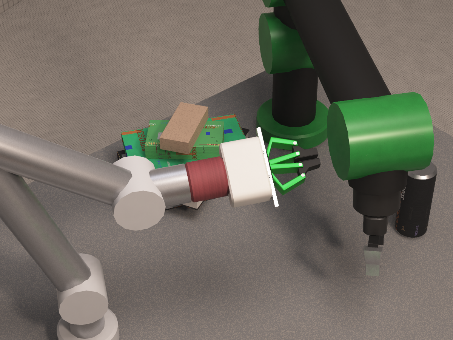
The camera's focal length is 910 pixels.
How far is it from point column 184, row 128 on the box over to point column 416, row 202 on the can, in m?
around 0.4 m
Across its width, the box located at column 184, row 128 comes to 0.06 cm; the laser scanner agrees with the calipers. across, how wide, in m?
About 0.06 m, going by the photo. Is 0.06 cm a typo?
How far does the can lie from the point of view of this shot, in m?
around 1.45 m
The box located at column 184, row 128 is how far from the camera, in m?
around 1.54 m
